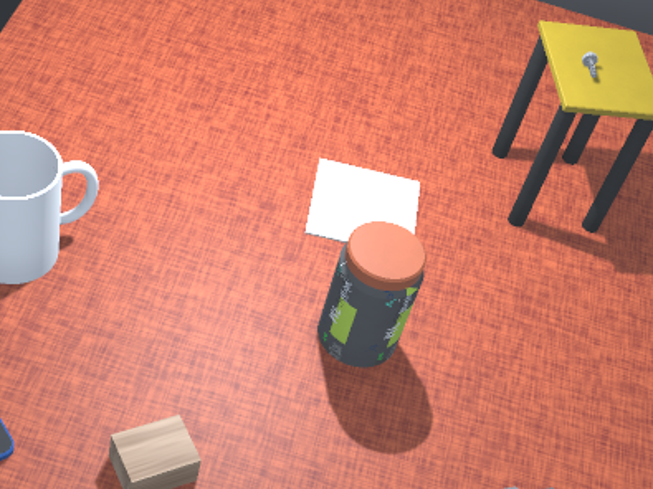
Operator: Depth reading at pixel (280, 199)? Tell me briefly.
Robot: 1176 mm or so.
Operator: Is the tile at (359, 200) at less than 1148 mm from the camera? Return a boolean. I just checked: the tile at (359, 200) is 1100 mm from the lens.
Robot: true
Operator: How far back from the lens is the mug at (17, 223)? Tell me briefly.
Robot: 911 mm from the camera.
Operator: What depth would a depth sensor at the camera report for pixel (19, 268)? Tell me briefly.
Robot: It's 950 mm away.
